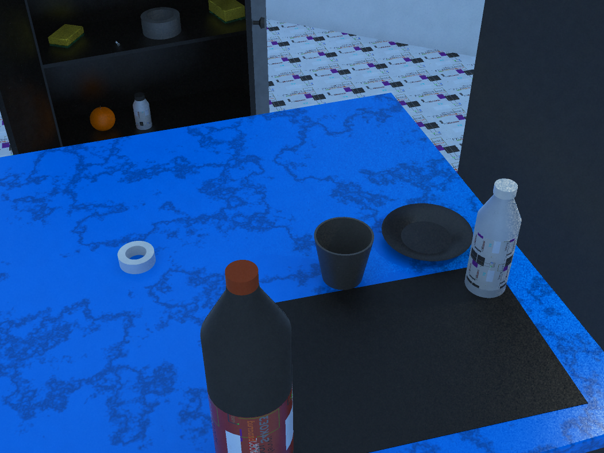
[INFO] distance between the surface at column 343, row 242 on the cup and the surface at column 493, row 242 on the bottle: 0.22 metres.
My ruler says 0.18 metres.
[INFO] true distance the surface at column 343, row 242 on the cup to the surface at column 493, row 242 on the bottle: 0.18 metres.
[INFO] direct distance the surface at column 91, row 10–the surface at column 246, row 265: 1.37 metres.
